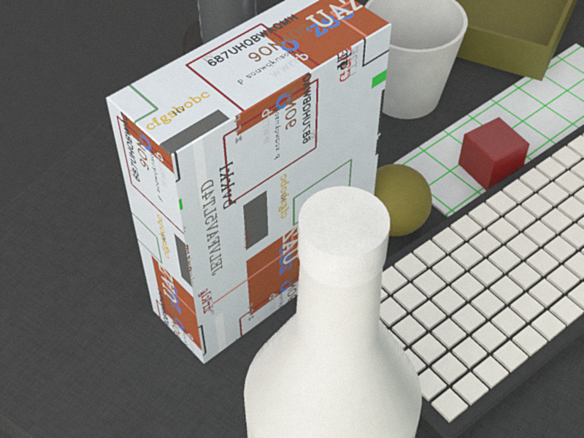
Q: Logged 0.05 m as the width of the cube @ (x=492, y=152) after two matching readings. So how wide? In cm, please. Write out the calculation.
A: True span: about 5.0 cm (as stated)
Answer: 5.0 cm
